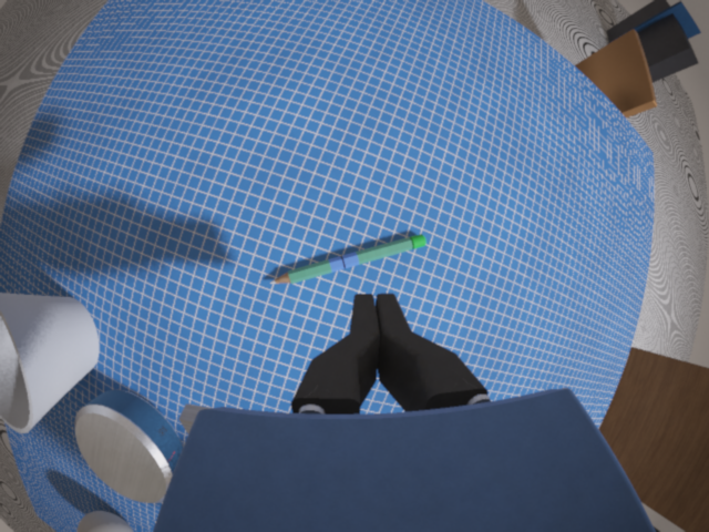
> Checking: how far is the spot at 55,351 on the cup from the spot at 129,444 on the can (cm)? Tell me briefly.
Roughly 7.2 cm in a straight line.
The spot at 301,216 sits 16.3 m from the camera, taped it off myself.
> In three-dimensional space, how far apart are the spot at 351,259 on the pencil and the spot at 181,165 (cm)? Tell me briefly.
~12.1 cm
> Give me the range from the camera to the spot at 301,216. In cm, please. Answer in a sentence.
About 16.3 cm, going by the photo. Is 16.3 m a typo?
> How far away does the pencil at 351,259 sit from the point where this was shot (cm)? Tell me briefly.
Close to 16.1 cm.
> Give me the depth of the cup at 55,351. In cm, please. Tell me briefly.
Roughly 9.4 cm from the viewpoint.
